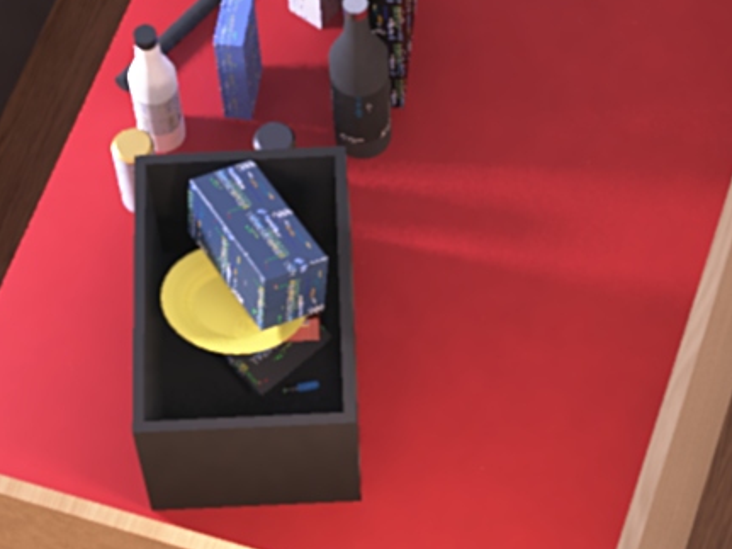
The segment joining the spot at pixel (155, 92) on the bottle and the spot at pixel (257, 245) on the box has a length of 0.36m.
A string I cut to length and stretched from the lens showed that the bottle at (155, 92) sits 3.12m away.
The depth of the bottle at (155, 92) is 3.12m.
